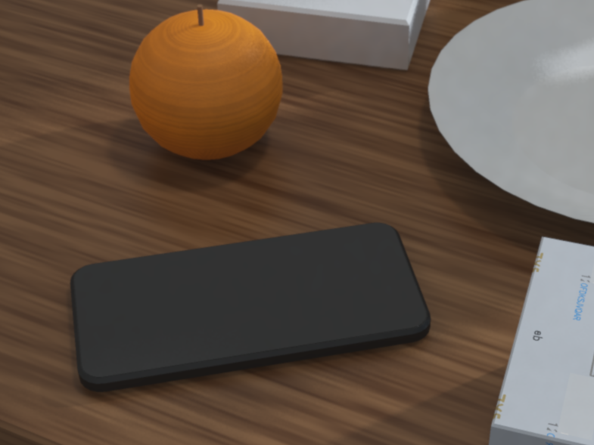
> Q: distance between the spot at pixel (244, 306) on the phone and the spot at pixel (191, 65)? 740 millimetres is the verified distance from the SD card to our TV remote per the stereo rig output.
117 millimetres.
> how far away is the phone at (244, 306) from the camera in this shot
527 millimetres.
